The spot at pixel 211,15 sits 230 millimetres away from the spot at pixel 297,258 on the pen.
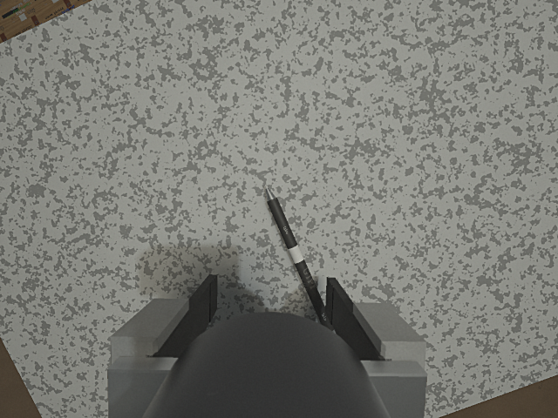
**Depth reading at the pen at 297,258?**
212 millimetres.

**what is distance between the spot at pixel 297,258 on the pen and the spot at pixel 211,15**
230 millimetres.

